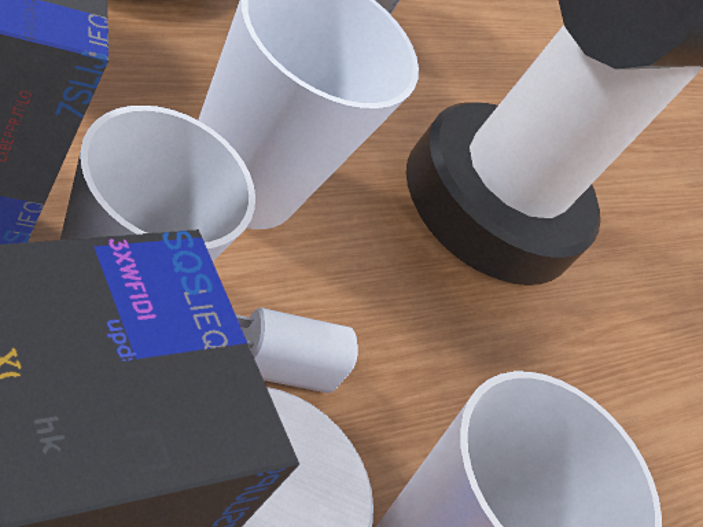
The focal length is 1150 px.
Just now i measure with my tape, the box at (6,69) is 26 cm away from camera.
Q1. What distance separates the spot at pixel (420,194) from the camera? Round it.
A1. It's 49 cm away.

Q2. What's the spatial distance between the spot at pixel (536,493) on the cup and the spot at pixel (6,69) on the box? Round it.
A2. I get 22 cm.

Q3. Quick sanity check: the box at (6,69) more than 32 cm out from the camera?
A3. No

